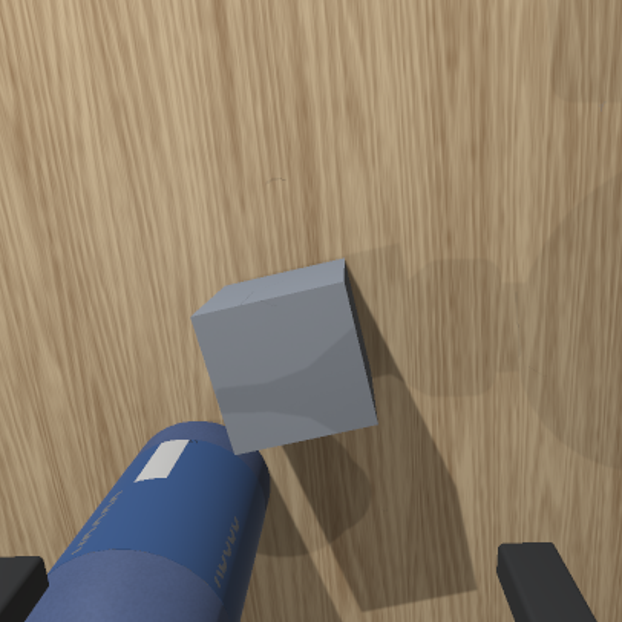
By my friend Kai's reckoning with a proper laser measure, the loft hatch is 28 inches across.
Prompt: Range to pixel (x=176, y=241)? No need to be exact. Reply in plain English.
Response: In camera coordinates, pixel (x=176, y=241) has a depth of 7 inches.

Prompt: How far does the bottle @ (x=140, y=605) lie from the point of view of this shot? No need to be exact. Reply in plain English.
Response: The camera is separated from the bottle @ (x=140, y=605) by 5 inches.

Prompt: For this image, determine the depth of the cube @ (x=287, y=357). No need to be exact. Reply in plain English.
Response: The distance from the camera to the cube @ (x=287, y=357) is 6 inches.

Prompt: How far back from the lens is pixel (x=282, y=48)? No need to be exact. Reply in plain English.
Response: The range from the camera to pixel (x=282, y=48) is 7 inches.

